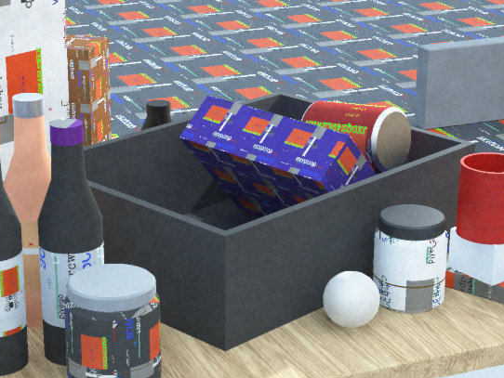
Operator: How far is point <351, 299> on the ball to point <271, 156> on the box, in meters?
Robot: about 0.21 m
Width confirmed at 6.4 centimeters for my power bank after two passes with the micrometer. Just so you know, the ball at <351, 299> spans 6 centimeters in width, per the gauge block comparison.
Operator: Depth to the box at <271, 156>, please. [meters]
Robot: about 1.63 m
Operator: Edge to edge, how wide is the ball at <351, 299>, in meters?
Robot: 0.06 m
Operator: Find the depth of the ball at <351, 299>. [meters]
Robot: about 1.48 m
